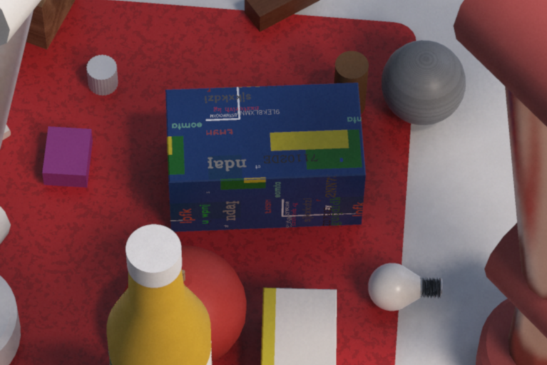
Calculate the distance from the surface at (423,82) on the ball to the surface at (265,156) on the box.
approx. 0.12 meters
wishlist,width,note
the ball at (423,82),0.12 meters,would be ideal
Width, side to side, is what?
approx. 0.06 meters
